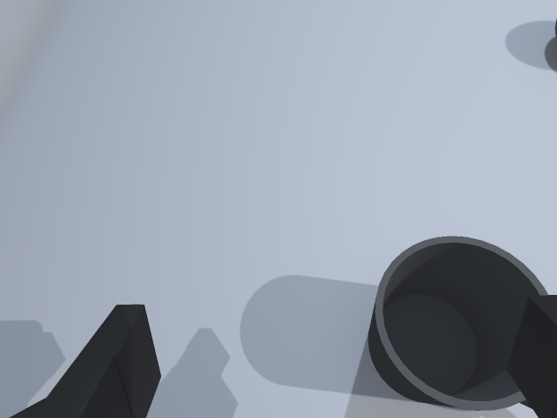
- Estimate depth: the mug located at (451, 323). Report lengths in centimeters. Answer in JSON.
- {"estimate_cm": 22.8}
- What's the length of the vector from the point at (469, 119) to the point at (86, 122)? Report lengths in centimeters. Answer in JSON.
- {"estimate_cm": 35.3}
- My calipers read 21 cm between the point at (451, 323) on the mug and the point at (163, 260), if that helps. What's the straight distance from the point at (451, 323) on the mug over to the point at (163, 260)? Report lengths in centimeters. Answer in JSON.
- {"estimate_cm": 21}
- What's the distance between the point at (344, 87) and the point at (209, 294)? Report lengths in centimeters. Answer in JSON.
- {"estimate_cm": 21.4}
